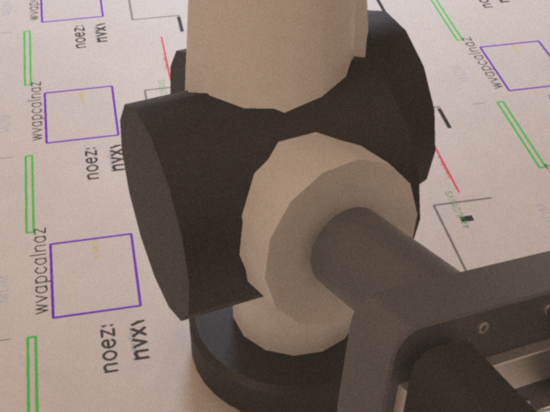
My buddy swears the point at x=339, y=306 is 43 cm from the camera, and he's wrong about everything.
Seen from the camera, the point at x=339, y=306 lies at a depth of 47 cm.
